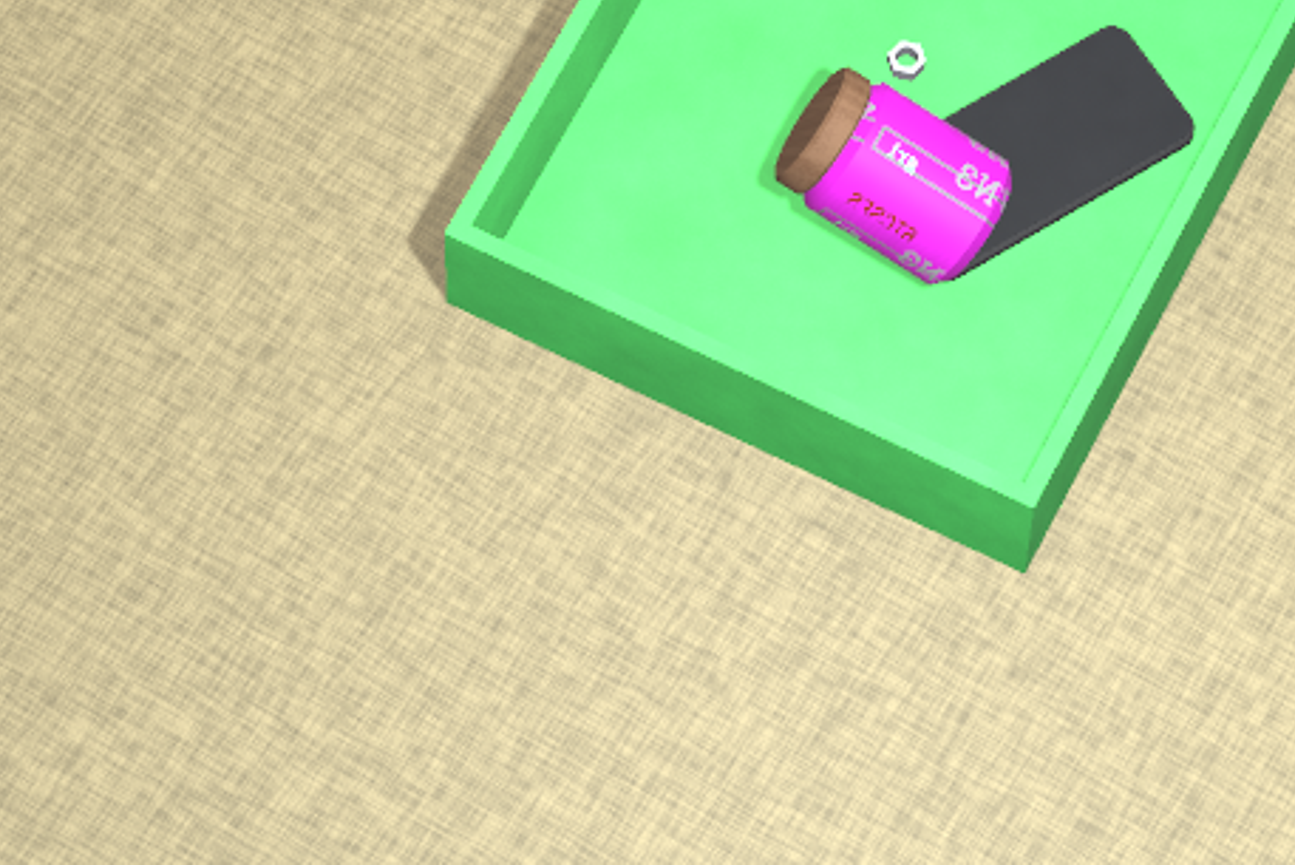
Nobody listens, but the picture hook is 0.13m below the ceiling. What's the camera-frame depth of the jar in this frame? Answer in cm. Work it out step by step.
Physical size ≈ 6.7 cm
Opposite edges: (855, 237), (932, 115)
Apparent size = √((932 − 855)² + (237 − 115)²) = 144 px
Focal length ≈ 7460 px
Depth = focal length × physical size / apparent size = 7460 × 6.7 / 144 = 347.1 cm
